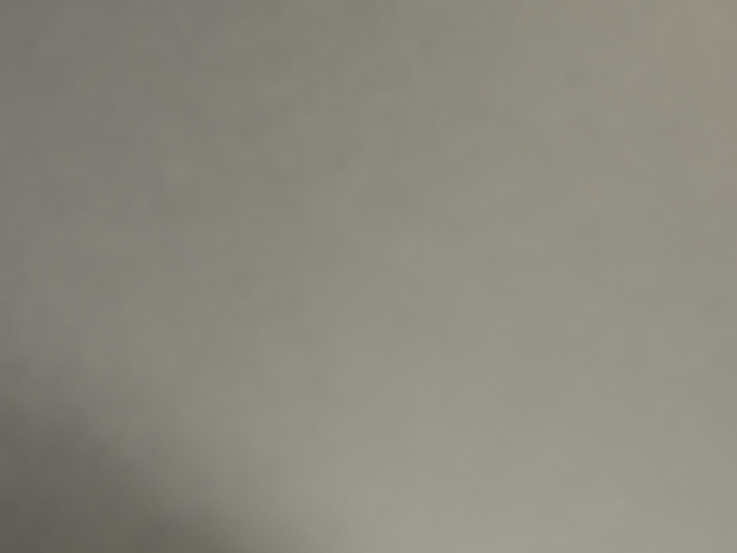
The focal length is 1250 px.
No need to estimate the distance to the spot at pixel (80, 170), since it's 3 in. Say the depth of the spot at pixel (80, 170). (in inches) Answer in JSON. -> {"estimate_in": 3}
